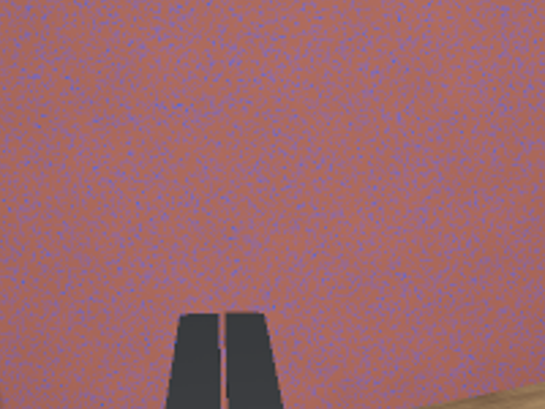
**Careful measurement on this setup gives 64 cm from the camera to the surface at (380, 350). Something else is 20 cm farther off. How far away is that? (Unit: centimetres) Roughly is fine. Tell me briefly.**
It works out to 84 cm.

